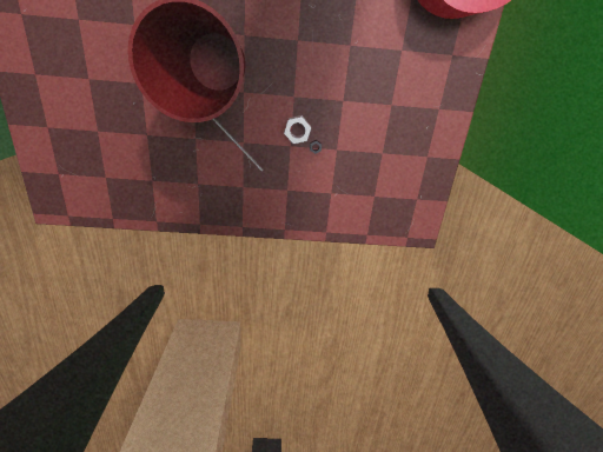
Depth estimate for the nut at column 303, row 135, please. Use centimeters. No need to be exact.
37 centimetres.
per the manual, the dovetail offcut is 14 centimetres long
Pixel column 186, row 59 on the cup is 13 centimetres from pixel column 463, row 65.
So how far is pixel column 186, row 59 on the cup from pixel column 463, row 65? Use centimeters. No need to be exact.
13 centimetres.
